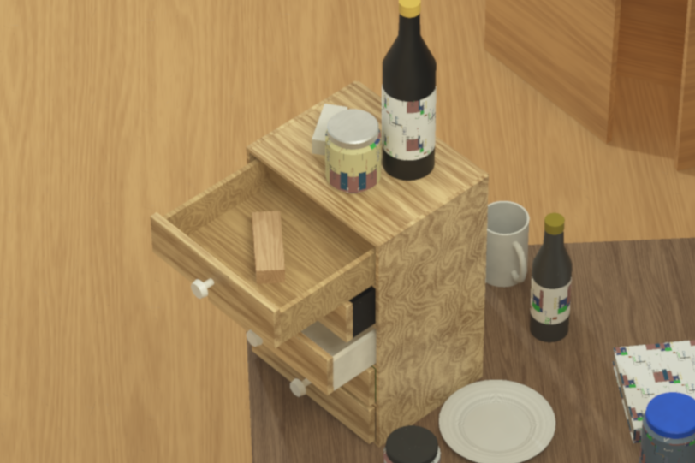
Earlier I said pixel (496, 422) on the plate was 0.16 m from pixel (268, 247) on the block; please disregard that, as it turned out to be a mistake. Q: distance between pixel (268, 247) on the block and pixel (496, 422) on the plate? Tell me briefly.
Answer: The distance is about 0.49 m.
